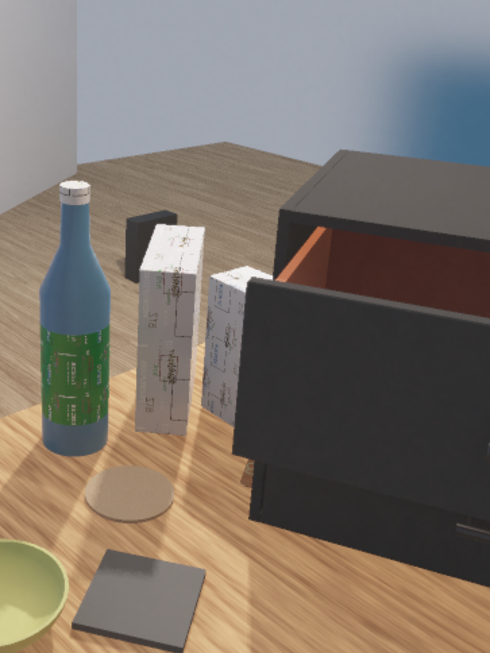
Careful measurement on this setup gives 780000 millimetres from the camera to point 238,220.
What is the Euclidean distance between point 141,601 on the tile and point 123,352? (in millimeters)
2550 millimetres
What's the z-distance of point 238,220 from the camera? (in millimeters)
About 4974 millimetres, going by the photo. Is 780000 millimetres a typo?
